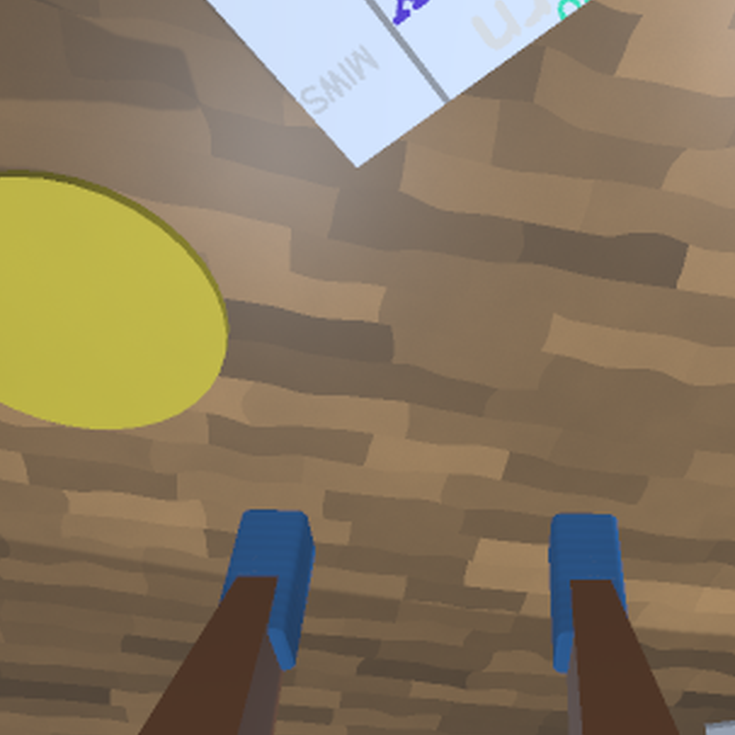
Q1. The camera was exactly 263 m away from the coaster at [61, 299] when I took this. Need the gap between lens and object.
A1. About 263 millimeters, going by the photo. Is 263 m a typo?

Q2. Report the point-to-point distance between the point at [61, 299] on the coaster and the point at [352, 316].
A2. 84 millimeters.

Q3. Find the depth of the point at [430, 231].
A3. 242 millimeters.

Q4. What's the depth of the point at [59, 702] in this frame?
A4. 422 millimeters.

